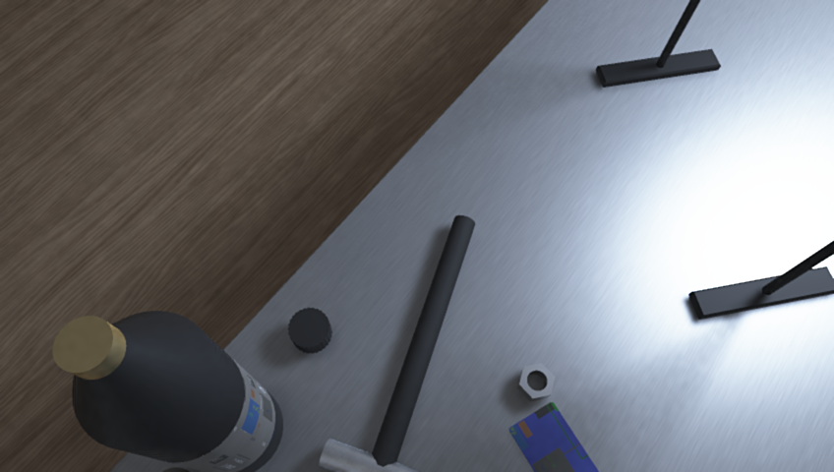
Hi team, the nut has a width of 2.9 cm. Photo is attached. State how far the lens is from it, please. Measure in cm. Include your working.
Actual size ≈ 2.9 cm (your figure)
Endpoints: (522, 368), (549, 395)
Size in the image = √((549 − 522)² + (395 − 368)²) = 38 px
Focal length ≈ 600 px
Depth = focal length × actual size / size in the image = 600 × 2.9 / 38 = 45.8 cm
